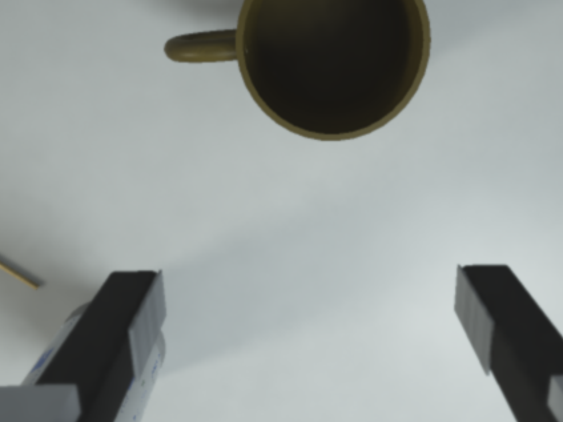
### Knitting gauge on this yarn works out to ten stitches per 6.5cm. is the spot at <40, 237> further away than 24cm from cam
Yes

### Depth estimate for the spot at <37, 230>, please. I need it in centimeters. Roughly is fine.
37cm

